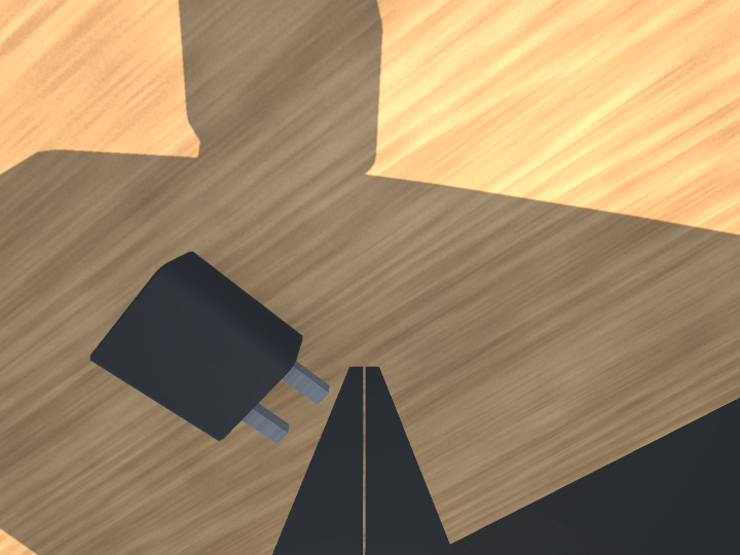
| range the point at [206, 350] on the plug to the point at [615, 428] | 161 mm |
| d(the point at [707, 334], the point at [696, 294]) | 19 mm |
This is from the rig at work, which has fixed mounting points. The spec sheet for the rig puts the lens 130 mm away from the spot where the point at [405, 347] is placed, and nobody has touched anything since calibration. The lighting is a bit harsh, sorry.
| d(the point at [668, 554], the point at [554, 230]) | 1949 mm |
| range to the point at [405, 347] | 130 mm |
